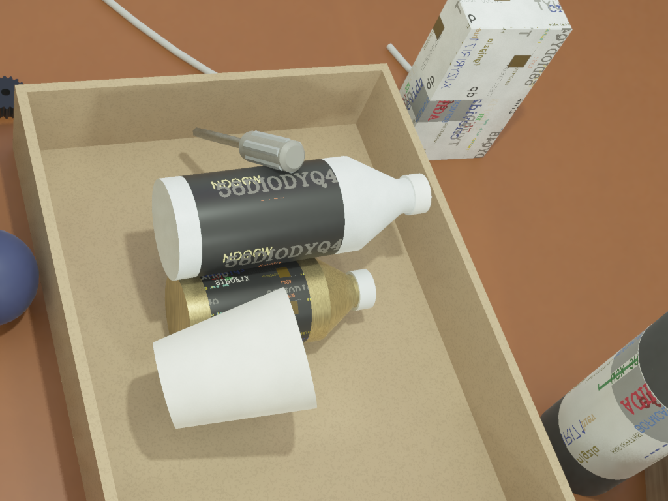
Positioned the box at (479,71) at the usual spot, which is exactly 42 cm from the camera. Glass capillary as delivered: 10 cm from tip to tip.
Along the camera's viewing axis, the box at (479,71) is 42 cm out.
